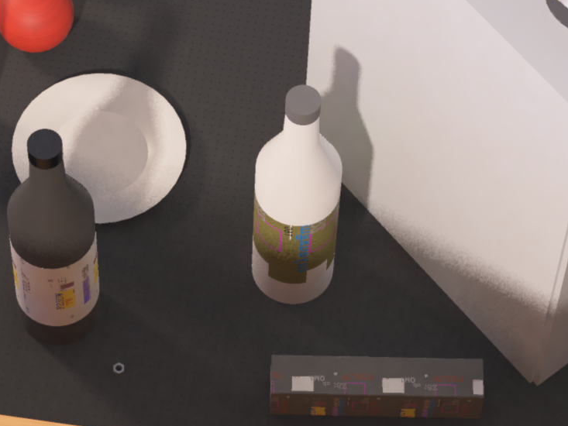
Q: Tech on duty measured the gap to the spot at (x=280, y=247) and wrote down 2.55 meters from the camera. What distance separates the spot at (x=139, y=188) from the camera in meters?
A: 2.69 m
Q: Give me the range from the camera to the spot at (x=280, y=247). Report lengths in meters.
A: 2.55 m
